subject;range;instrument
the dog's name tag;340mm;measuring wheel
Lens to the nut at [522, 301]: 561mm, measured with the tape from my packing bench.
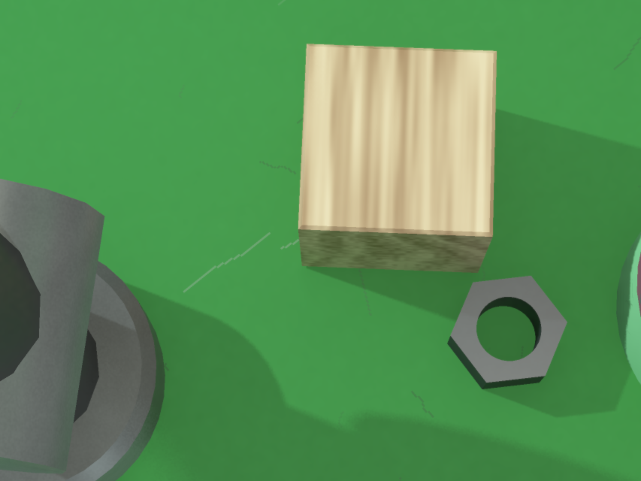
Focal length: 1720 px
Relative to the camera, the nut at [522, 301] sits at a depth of 561mm.
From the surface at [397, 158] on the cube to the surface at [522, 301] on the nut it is 70mm.
